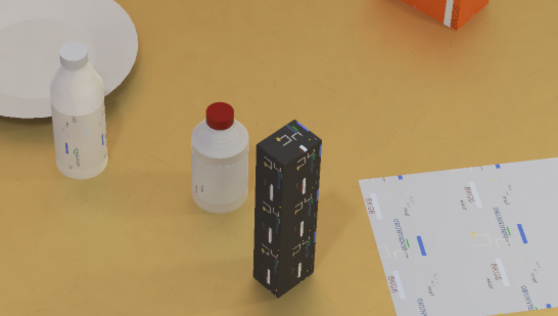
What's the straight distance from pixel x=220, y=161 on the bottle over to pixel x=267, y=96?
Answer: around 21 cm
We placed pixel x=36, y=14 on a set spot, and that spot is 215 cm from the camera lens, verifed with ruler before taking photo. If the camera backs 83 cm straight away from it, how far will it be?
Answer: 298 cm
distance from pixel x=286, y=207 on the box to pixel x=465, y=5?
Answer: around 49 cm
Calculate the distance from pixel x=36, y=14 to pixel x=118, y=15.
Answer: around 10 cm
